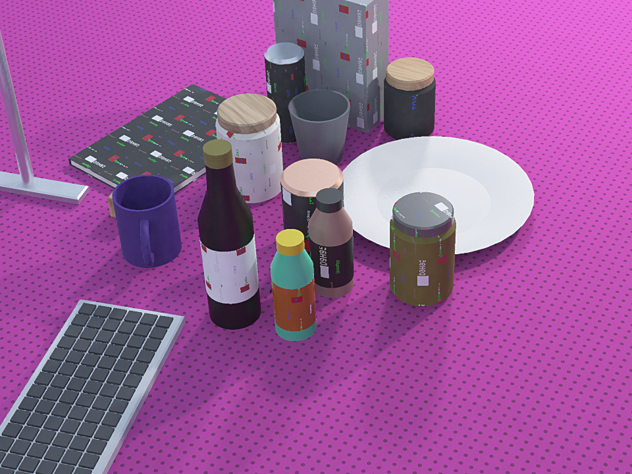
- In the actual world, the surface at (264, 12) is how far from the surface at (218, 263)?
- 0.76 m
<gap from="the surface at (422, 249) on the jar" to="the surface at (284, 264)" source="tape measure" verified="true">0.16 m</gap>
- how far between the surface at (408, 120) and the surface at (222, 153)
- 0.46 m
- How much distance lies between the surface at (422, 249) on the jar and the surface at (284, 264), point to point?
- 0.16 m
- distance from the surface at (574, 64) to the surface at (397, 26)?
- 0.3 m
